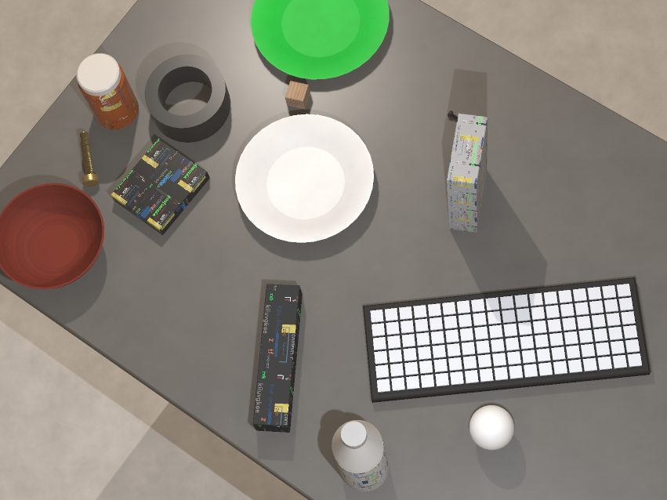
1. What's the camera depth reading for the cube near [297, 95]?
2.11m
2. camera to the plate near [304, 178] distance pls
2.09m
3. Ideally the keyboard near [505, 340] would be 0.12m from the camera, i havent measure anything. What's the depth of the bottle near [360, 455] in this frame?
1.8m
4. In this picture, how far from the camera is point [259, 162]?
2.1m
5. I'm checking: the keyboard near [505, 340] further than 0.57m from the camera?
yes
